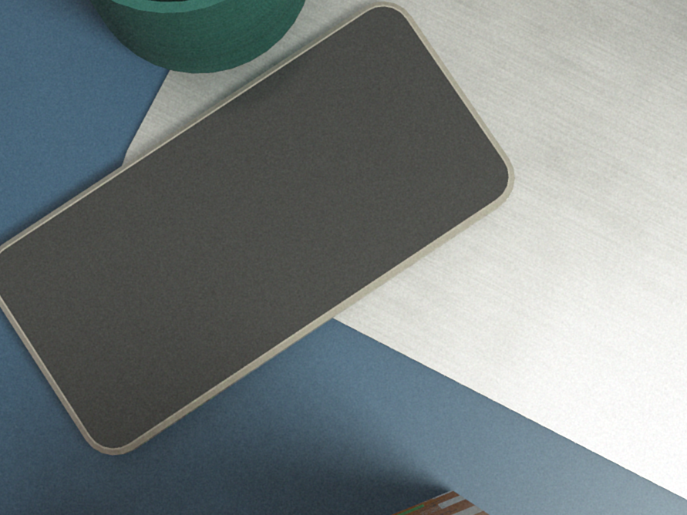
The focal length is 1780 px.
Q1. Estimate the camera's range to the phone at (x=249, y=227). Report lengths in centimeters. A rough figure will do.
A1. 54 cm.

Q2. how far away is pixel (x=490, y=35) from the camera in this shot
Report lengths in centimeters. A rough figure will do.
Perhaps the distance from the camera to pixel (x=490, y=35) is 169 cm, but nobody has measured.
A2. 55 cm.

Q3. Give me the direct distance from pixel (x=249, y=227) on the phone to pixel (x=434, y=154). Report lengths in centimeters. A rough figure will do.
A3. 6 cm.

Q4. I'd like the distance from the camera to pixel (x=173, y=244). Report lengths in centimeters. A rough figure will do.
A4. 54 cm.

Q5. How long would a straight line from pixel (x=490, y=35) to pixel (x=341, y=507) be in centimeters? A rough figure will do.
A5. 15 cm.

